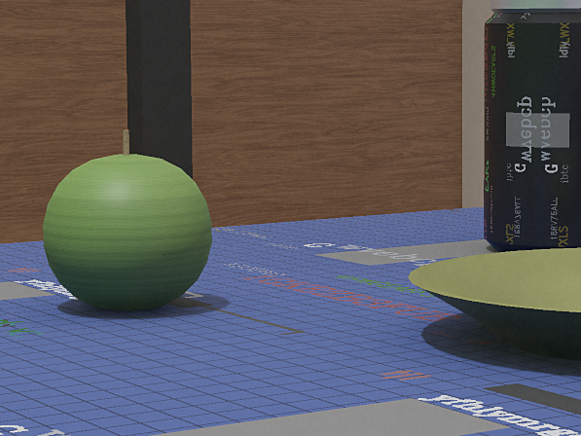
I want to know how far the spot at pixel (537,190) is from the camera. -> 893 millimeters
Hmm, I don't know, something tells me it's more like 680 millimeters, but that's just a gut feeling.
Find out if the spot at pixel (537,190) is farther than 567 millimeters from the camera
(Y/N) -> Y
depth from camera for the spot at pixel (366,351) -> 650 millimeters
